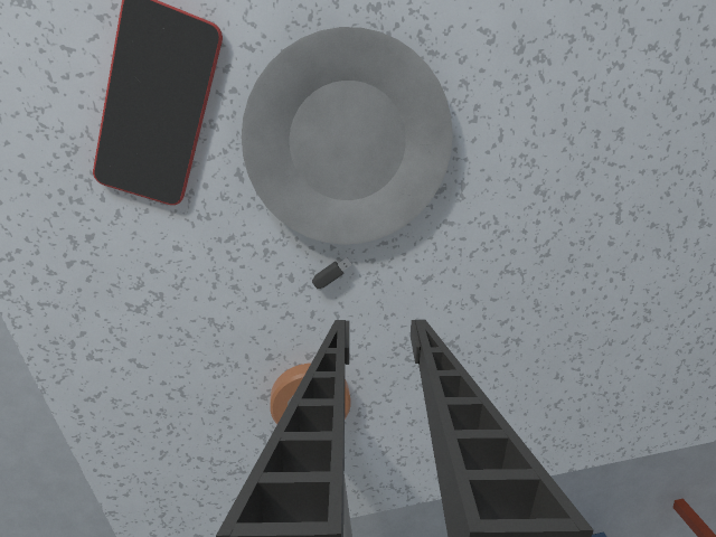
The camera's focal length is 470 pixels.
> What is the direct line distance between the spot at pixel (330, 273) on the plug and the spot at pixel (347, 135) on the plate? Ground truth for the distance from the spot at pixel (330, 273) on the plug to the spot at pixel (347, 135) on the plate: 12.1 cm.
12.1 cm
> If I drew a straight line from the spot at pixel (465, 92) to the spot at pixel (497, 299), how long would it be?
approximately 20.2 cm
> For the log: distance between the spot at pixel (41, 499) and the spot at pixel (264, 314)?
approximately 140.4 cm
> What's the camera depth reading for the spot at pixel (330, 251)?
approximately 42.9 cm
